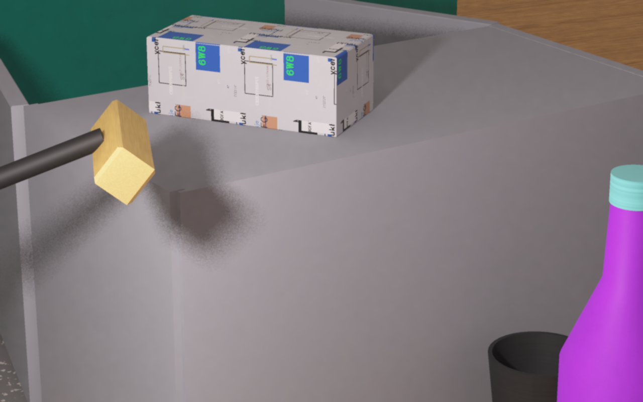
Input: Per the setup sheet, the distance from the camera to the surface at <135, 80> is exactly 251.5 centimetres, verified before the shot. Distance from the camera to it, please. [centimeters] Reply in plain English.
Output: According to the information above, 251.5 cm.
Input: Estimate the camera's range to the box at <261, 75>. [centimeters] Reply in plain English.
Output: The camera is 157.7 cm from the box at <261, 75>.
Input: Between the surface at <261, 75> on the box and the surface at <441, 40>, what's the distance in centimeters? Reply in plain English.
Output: It comes to 37.8 cm.
